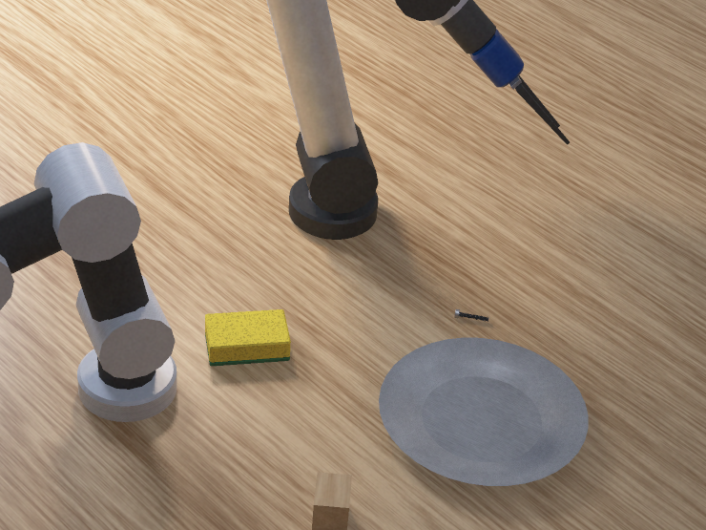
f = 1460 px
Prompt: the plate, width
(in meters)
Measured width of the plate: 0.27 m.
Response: 0.27 m.

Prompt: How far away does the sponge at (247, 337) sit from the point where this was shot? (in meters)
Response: Approx. 1.92 m.

